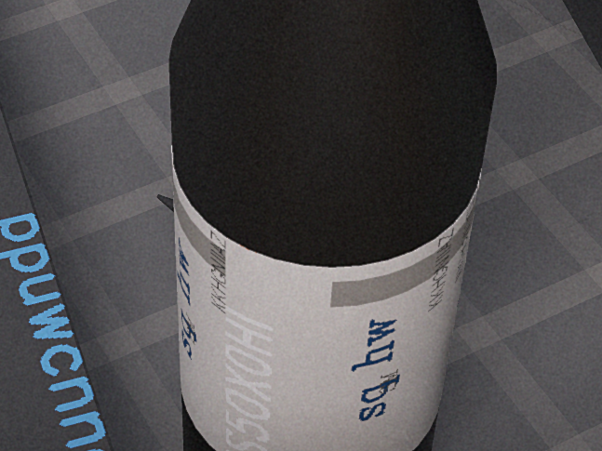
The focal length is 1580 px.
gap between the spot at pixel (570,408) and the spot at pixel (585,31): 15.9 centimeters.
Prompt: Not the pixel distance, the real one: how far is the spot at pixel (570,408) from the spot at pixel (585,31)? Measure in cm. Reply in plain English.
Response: Going straight from the spot at pixel (570,408) to the spot at pixel (585,31) covers 15.9 centimeters.

